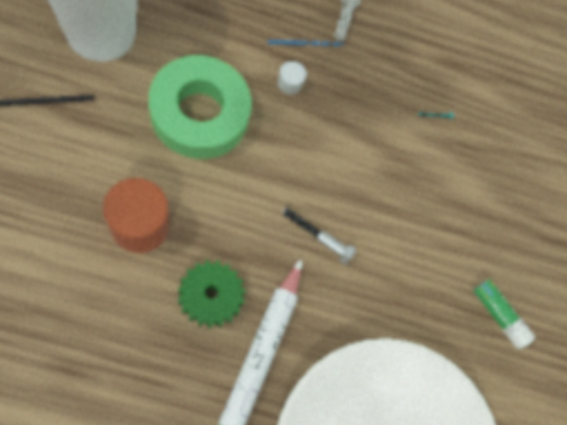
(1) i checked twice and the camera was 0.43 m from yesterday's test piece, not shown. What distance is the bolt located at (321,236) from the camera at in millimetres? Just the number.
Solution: 416
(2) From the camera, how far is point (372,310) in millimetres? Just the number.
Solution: 415
